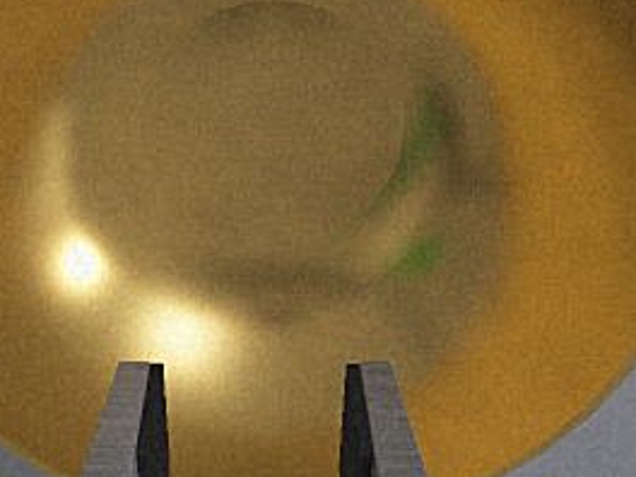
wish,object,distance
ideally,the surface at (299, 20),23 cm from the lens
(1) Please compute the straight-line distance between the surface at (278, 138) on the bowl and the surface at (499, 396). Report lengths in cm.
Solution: ~8.8 cm
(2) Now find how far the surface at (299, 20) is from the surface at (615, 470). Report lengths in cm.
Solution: ~19.5 cm
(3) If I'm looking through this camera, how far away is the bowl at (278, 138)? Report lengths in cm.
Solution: ~22.8 cm
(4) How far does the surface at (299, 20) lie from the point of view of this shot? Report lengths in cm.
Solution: ~21.2 cm
